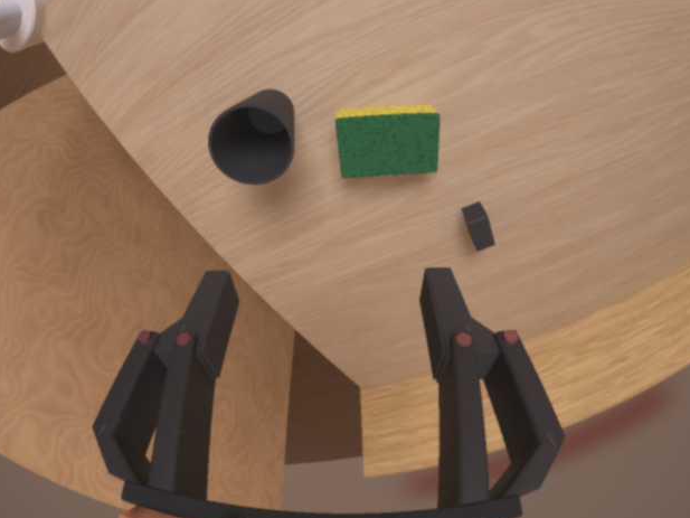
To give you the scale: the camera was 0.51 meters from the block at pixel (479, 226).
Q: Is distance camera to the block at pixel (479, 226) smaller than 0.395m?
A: nope
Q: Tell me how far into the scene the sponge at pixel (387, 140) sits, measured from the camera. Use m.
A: 0.417
